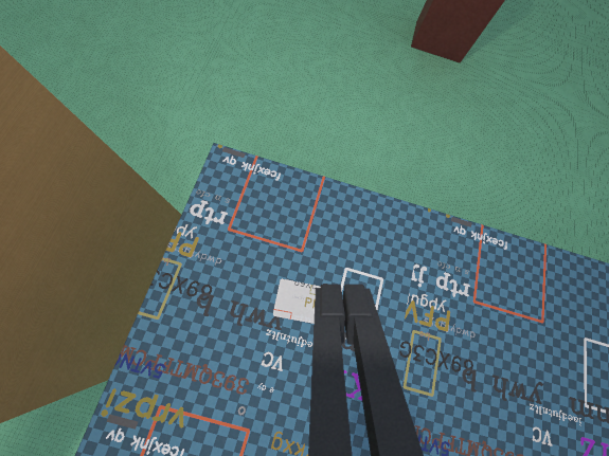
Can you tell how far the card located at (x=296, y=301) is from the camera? approx. 0.408 meters
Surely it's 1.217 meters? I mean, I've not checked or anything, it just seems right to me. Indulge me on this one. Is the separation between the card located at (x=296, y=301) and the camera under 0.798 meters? yep
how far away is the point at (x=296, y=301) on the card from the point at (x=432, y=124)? approx. 1.38 meters
